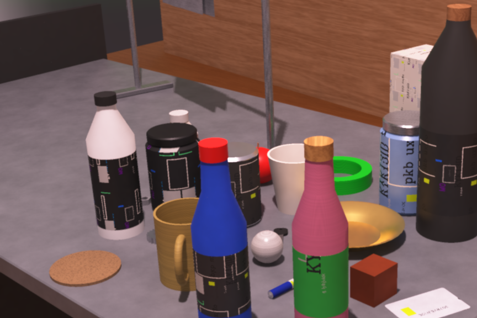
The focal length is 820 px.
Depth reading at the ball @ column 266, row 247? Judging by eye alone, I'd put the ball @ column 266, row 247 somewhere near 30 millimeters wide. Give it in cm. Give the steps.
Actual span ≈ 4.2 cm
Edges: (255, 235), (278, 258)
Span in the image = √((278 − 255)² + (258 − 235)²) = 33 px
Distance = focal length × actual span ÷ span in the image = 820 × 4.2 ÷ 33 = 104.4 cm
